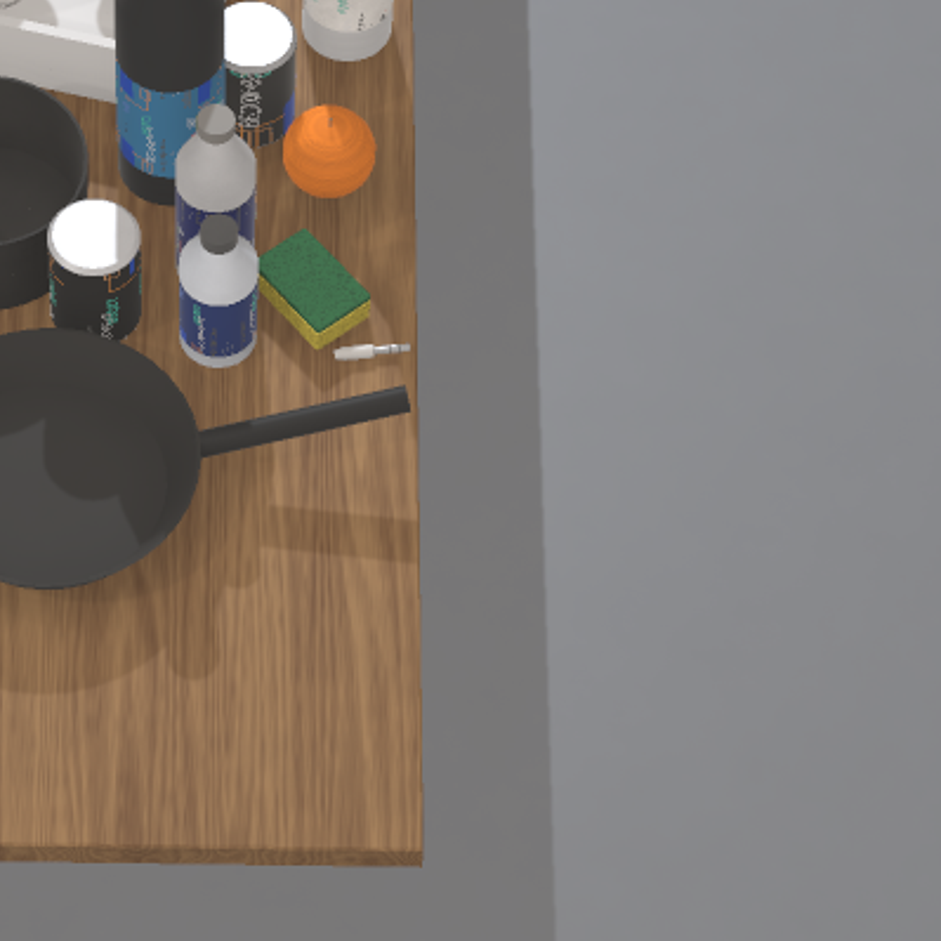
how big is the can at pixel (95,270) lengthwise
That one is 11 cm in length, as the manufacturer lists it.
11 cm
